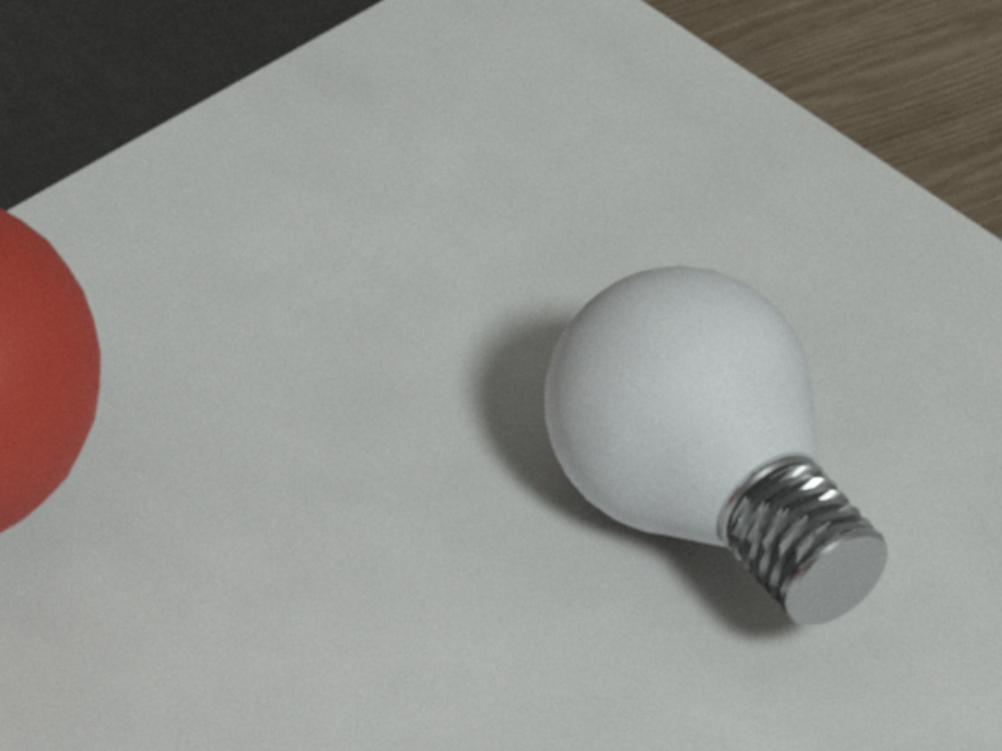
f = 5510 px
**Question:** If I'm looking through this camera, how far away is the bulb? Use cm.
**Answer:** 112.7

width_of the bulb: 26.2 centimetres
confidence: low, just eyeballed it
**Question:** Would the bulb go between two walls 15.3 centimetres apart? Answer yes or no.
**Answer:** yes

